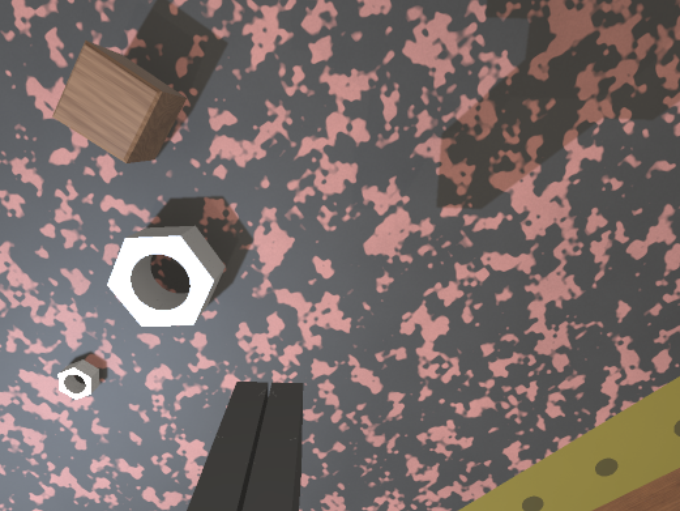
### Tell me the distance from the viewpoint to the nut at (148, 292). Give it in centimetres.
Approx. 15.2 cm.

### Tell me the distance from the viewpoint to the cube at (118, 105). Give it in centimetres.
Approx. 12.2 cm.

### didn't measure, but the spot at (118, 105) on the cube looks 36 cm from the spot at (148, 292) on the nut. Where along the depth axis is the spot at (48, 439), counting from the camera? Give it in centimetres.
Approx. 17.8 cm.

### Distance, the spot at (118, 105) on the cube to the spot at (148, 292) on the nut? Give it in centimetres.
Approx. 6.4 cm.

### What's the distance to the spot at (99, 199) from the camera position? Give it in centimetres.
Approx. 15.2 cm.

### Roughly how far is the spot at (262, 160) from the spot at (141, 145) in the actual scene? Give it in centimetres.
Approx. 3.9 cm.

